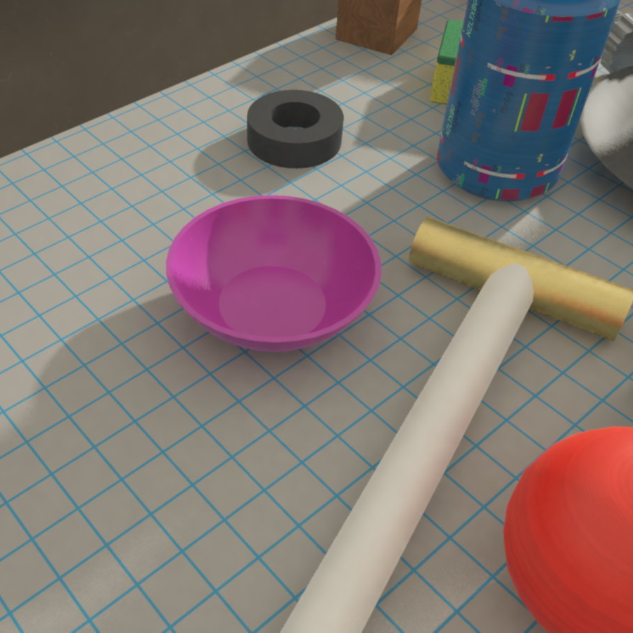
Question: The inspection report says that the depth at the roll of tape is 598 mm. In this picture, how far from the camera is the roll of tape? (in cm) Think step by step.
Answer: Depth ≈ 59.8 cm, as given
Answer: 59.8 cm
